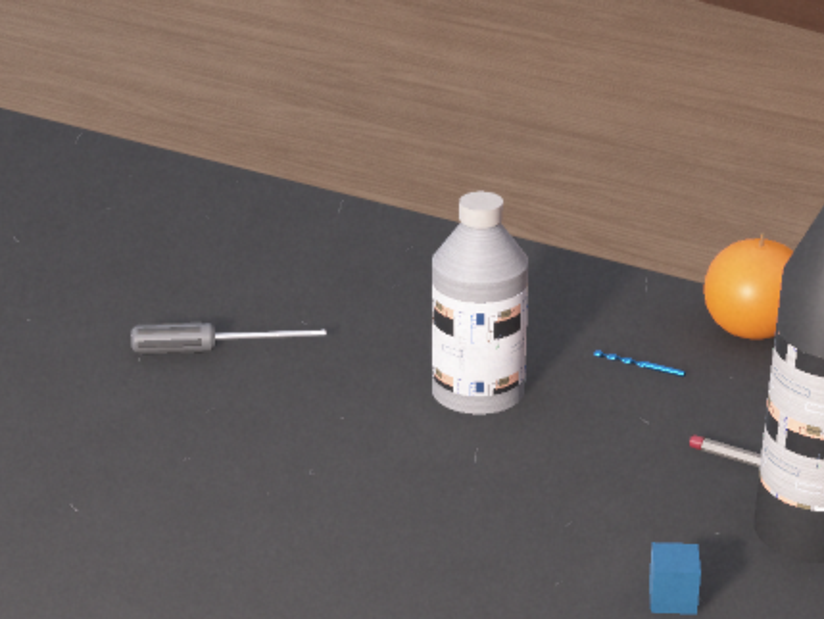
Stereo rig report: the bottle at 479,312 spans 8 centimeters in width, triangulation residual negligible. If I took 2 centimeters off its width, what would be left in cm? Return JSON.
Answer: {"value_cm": 6}
